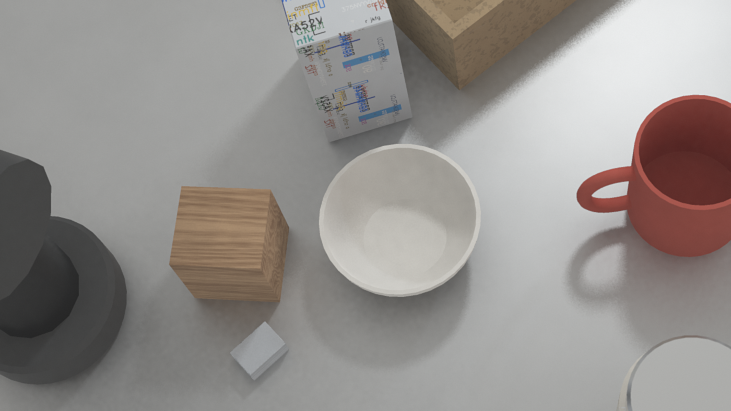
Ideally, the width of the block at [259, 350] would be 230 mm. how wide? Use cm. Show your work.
Depth ≈ 88.0 cm
Edge pixels: (241, 366), (277, 335)
Apparent span = sqrt((277 - 241)^2 + (366 - 335)^2) = 48 px
Focal length ≈ 1310 px
True span = depth * apparent span / focal length = 88.0 * 48 / 1310 = 3.2 cm
